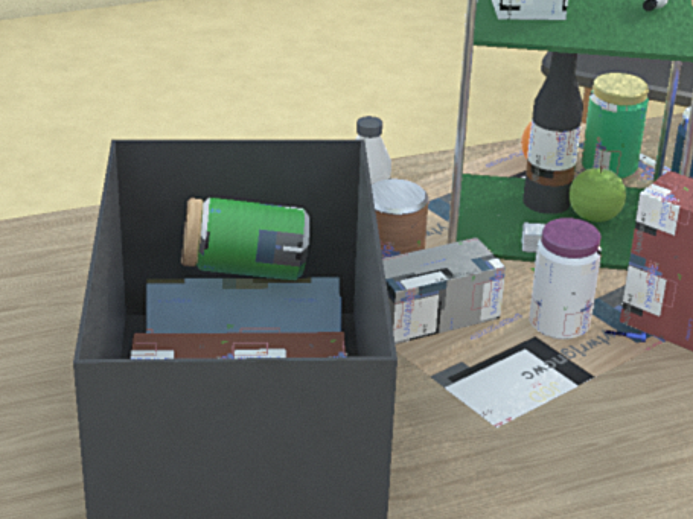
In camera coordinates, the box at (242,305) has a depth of 57 inches.
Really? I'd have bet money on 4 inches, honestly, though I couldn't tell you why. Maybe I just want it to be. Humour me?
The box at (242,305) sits 57 inches from the camera.
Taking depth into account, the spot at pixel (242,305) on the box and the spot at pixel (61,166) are 72 inches apart.
